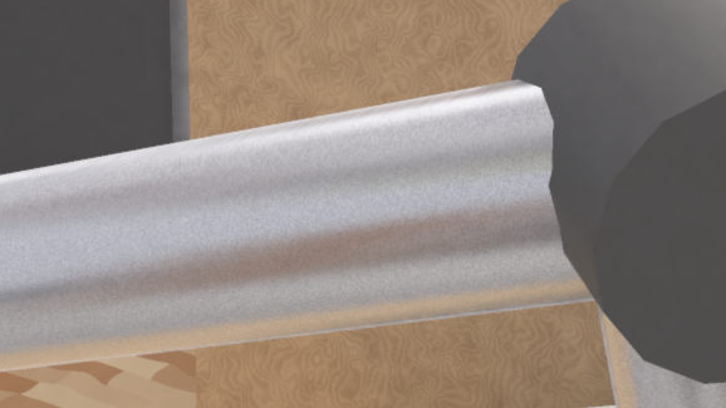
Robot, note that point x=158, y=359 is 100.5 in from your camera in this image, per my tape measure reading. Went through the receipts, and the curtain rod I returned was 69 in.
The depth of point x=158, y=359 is 100.5 in.
